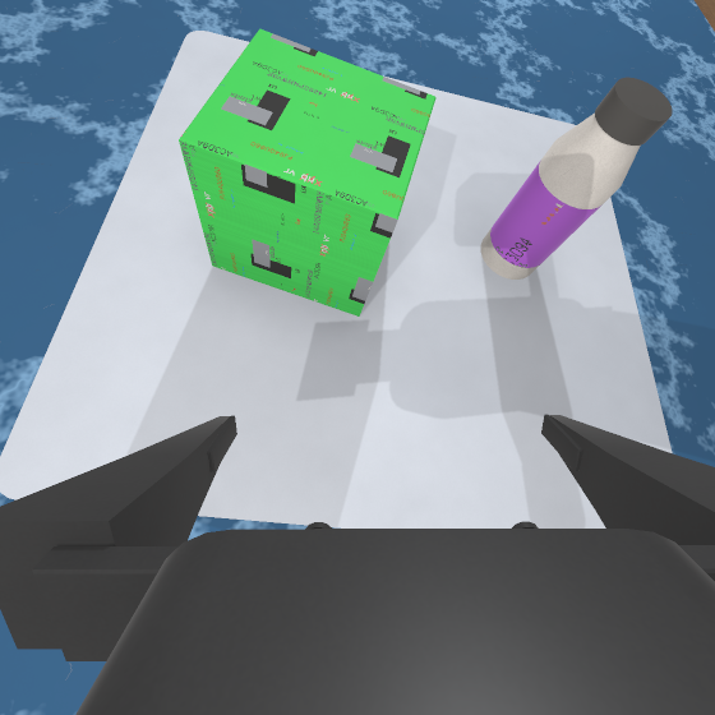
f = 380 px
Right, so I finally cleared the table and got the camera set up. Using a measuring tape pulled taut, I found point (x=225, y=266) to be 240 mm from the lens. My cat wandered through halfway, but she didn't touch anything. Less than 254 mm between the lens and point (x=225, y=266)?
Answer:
Yes.
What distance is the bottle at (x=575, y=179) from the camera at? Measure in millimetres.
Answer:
209 mm.
